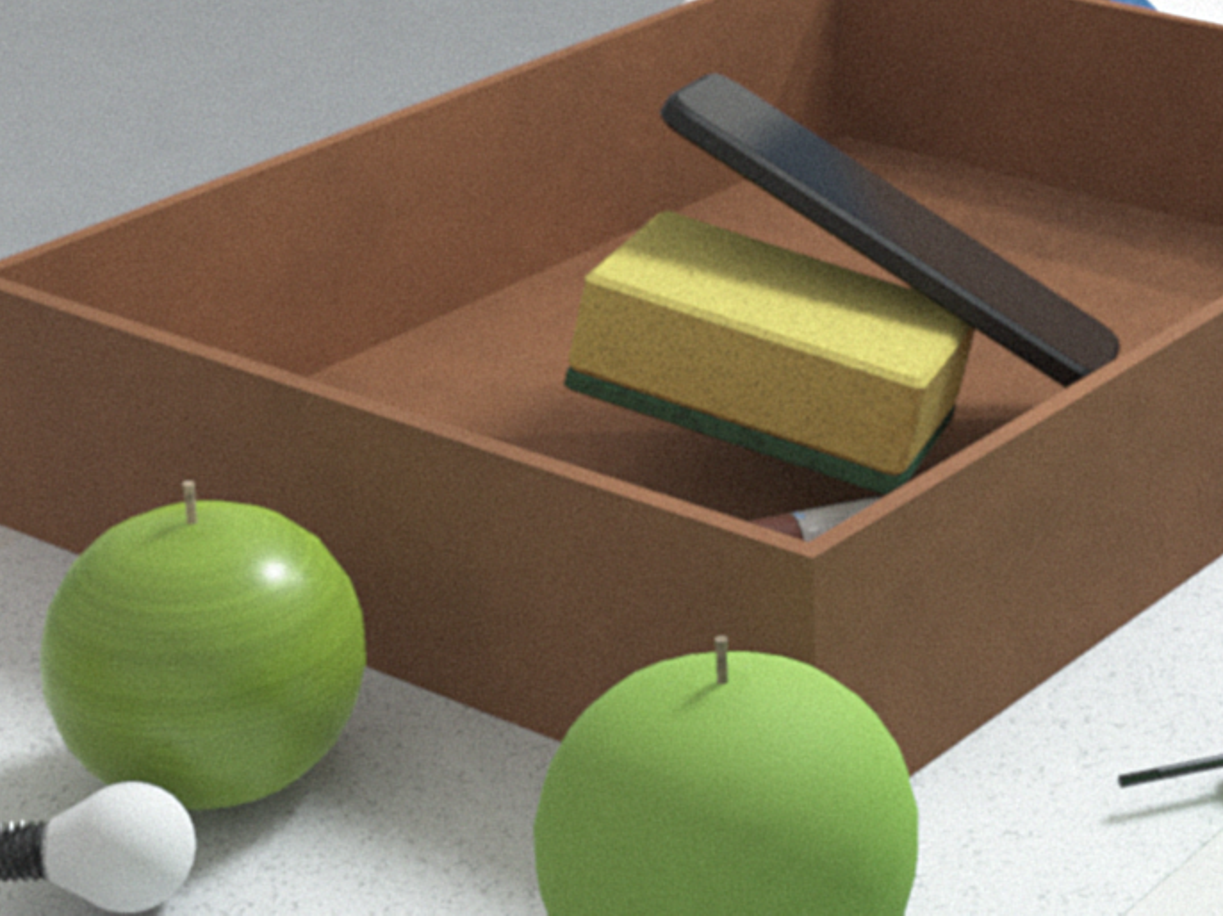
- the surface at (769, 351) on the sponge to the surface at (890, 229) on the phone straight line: 2.4 inches.
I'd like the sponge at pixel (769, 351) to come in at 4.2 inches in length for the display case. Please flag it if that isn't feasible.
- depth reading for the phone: 37.4 inches.
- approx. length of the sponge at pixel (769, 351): 4.4 inches.
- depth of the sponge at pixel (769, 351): 35.9 inches.
